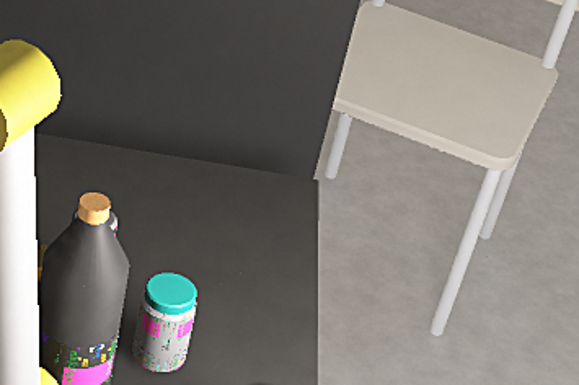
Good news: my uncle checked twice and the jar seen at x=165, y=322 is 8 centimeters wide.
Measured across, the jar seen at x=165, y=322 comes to 8 centimeters.
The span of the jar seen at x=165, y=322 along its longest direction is 15 centimeters.
